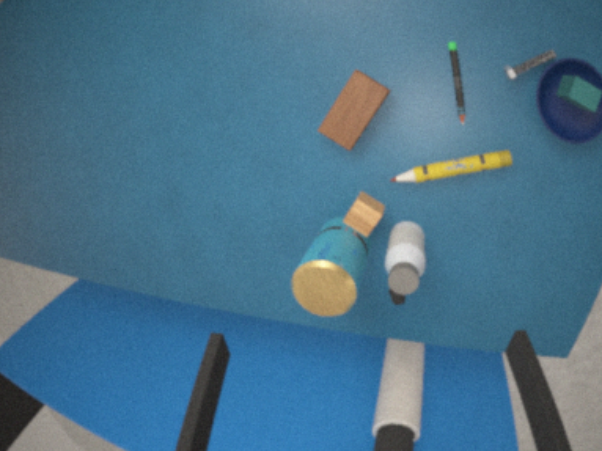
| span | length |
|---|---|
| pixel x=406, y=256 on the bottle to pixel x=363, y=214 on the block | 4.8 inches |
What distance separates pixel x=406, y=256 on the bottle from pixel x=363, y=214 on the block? 4.8 inches.
